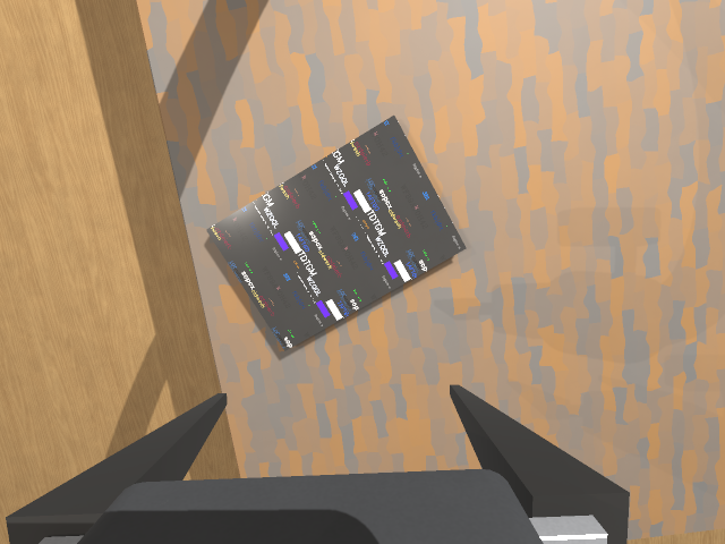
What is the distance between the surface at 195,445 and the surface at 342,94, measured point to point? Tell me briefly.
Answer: I get 14.8 inches.
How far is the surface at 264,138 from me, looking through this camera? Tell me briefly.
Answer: 16.6 inches.
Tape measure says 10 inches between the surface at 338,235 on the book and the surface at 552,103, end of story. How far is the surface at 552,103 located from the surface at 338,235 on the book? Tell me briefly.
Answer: It comes to 10 inches.
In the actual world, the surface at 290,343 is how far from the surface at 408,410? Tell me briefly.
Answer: I get 6.3 inches.
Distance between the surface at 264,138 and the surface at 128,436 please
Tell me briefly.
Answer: 44.1 inches
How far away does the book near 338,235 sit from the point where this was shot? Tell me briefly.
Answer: It's 15.8 inches away.
